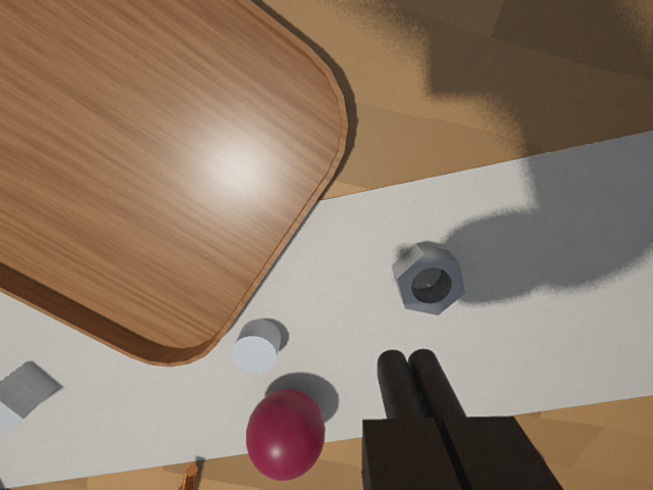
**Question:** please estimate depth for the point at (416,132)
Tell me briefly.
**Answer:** Close to 19.1 cm.

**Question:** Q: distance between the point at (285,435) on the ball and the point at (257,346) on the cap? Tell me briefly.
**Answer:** Close to 5.8 cm.

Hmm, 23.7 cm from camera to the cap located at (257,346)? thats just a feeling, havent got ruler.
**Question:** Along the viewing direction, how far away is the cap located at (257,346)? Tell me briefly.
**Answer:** Around 21.7 cm.

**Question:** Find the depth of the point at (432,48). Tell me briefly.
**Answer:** It's roughly 17.6 cm from the lens.

